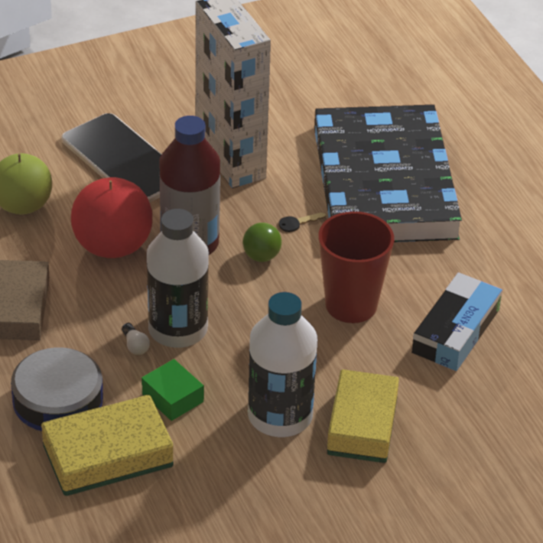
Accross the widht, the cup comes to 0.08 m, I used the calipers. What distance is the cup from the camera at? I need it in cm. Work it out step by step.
Actual size = 8.0 cm (your figure)
Endpoints: (320, 258), (385, 275)
Size in pixels = sqrt((385 - 320)**2 + (275 - 258)**2) = 67 px
Focal length ~ 2020 px
Depth = focal length * actual size / size in pixels = 2020 * 8.0 / 67 = 241.2 cm
